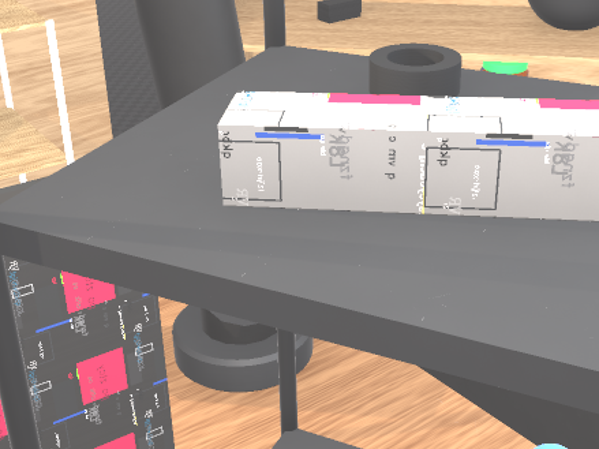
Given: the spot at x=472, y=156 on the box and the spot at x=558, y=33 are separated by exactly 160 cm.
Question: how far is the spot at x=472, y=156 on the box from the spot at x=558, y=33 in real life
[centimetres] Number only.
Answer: 160

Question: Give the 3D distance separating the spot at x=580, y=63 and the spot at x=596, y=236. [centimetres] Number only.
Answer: 144.8

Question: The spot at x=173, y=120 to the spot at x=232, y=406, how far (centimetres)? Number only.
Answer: 50.5

